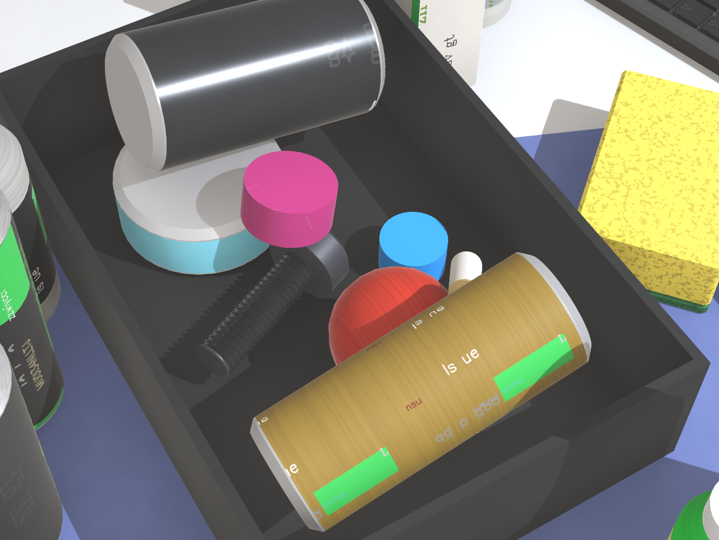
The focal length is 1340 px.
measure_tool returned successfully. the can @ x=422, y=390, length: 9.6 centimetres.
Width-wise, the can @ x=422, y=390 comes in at 3.7 centimetres.
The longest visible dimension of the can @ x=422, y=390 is 9.6 centimetres.
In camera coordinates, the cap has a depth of 44.3 centimetres.
